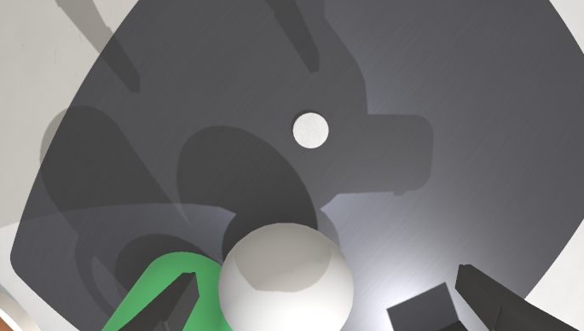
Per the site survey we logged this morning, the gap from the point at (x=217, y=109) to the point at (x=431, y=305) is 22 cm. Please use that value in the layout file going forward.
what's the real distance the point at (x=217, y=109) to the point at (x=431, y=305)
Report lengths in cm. 22 cm
